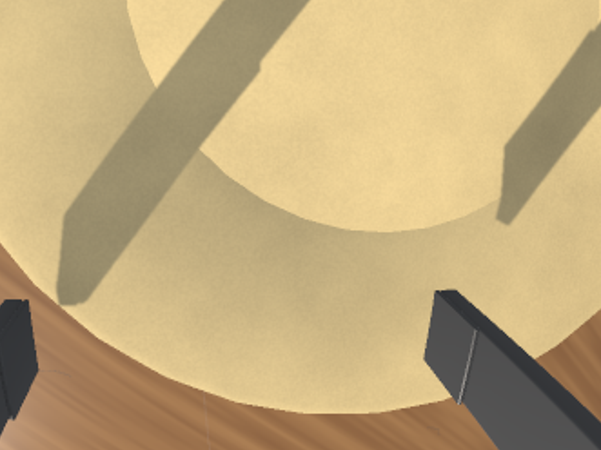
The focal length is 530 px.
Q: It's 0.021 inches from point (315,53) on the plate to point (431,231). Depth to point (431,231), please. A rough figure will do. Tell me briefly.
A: 6 inches or so.
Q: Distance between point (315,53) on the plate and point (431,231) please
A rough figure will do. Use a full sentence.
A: About 2 inches, going by the photo. Is 0.021 inches a typo?
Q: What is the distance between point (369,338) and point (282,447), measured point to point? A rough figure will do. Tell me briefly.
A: My estimate is 2 inches.
